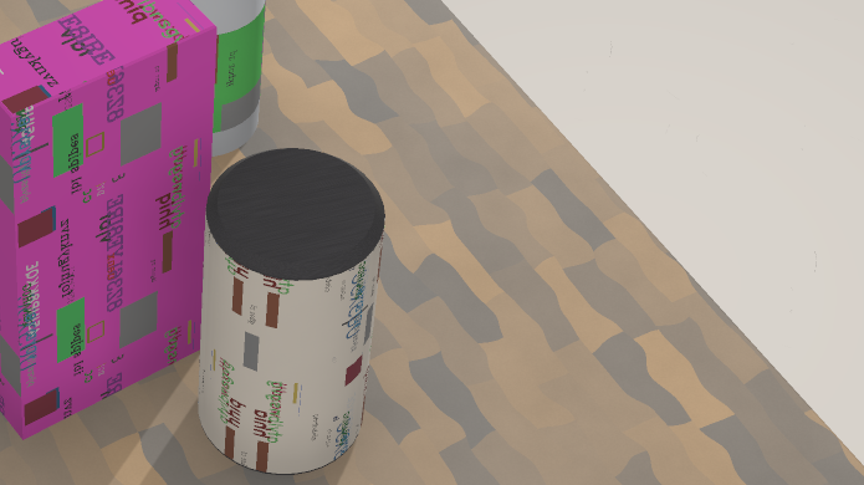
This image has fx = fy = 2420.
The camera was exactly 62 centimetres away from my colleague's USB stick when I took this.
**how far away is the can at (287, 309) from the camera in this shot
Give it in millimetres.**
Around 877 mm.

